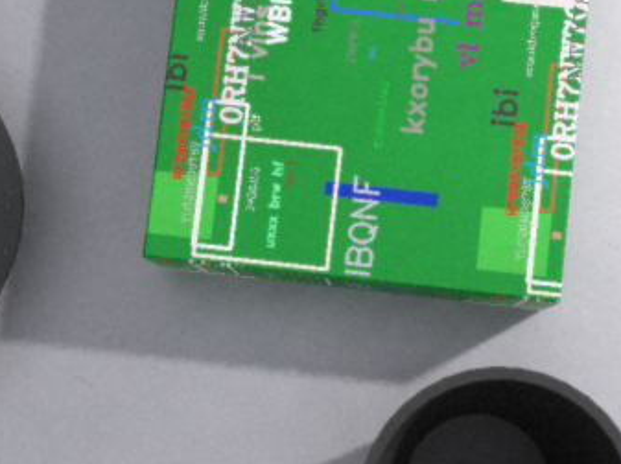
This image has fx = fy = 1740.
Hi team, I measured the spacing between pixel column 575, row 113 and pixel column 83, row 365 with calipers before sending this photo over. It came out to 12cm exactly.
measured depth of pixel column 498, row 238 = 34cm
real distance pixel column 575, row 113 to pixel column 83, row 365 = 12cm
